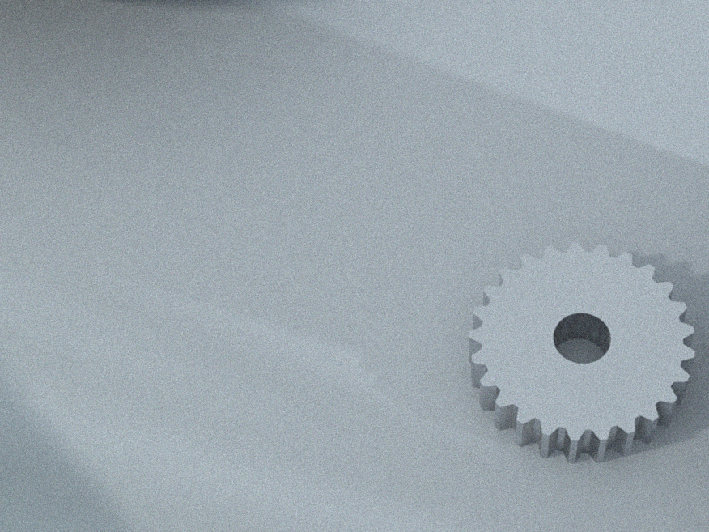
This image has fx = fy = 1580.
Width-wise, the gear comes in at 0.04 m.
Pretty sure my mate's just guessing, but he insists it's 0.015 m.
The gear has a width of 0.04 m.
